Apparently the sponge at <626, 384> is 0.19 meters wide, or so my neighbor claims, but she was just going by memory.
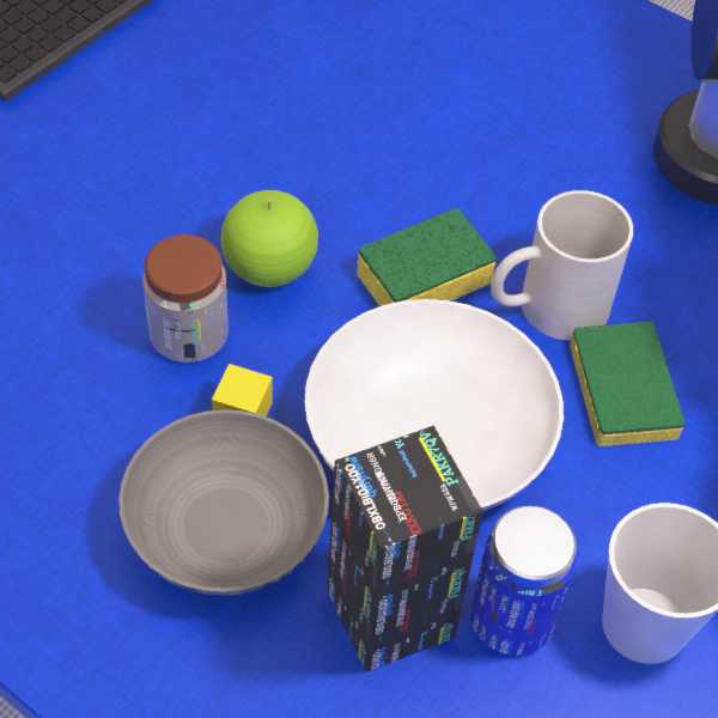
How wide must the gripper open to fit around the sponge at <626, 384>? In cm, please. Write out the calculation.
Depth ≈ 119.6 cm
Edges: (583, 395), (668, 372)
Span in the image = √((668 - 583)² + (395 - 372)²) = 88 px
Focal length ≈ 1490 px
Physical span = depth · span in the image / focal length = 119.6 · 88 / 1490 = 7.1 cm
